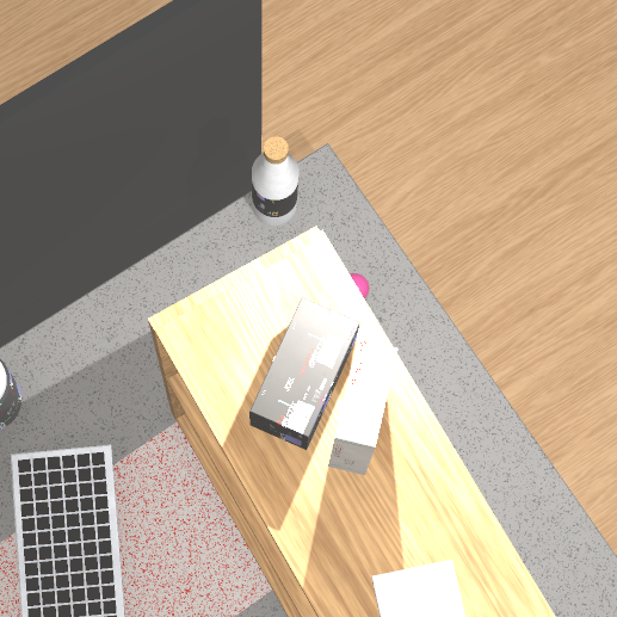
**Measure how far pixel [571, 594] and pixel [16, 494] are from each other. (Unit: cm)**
72 cm

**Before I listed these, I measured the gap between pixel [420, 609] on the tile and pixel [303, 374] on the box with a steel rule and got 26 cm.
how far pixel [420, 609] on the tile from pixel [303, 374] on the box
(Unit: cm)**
26 cm

